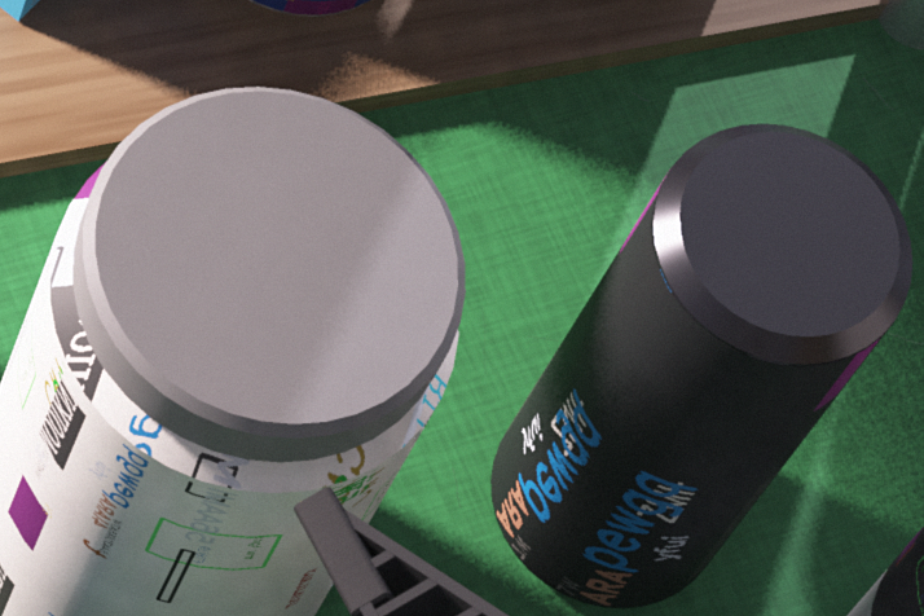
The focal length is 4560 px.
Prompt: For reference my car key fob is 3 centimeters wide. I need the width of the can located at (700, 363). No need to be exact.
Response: 5 centimeters or so.

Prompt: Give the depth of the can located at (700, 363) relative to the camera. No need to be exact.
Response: I'd say 90 centimeters.

